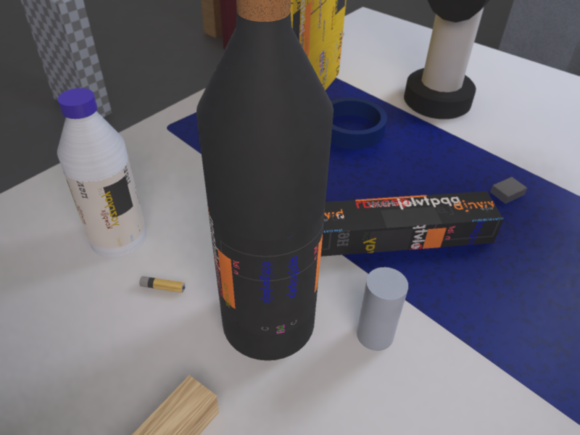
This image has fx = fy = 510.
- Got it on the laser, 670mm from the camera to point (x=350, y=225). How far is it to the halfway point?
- 335mm
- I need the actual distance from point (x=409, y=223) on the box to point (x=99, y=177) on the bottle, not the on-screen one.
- roughly 389mm
